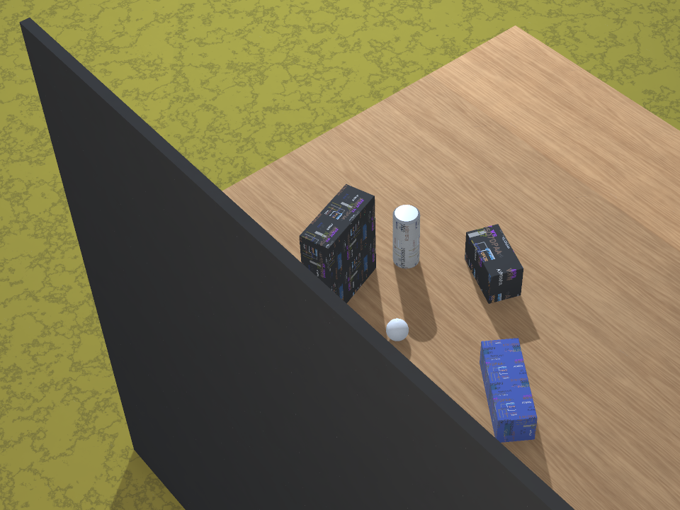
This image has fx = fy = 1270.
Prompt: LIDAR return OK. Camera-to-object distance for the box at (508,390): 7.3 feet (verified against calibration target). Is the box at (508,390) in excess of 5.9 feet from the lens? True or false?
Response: True

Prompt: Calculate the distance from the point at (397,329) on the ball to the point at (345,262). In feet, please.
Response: 0.5 feet

